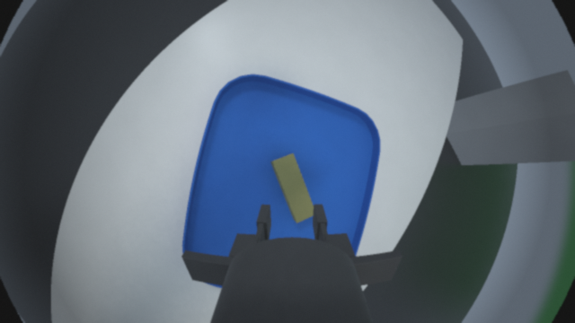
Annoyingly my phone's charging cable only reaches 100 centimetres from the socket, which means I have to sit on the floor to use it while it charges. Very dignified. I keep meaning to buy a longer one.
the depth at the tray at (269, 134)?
23.8 centimetres
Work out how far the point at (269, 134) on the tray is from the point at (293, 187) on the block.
7.3 centimetres
